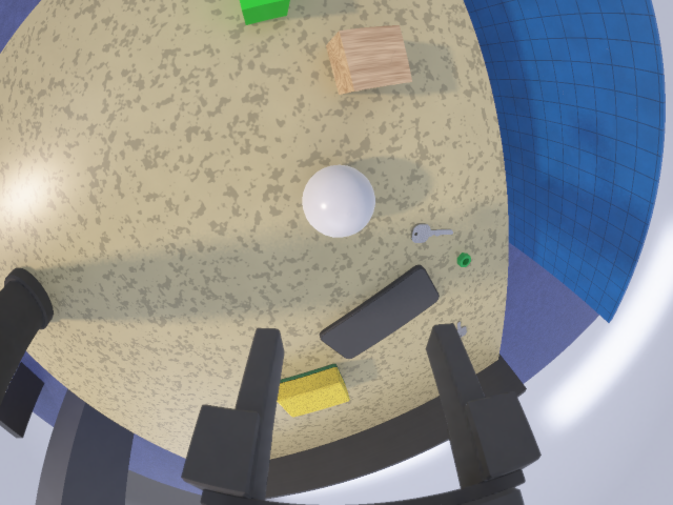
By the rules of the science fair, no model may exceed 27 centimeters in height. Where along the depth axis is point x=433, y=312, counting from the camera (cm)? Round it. 35 centimeters
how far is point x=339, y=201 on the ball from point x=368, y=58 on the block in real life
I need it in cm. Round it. 10 centimeters
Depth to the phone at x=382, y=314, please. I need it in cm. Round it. 31 centimeters
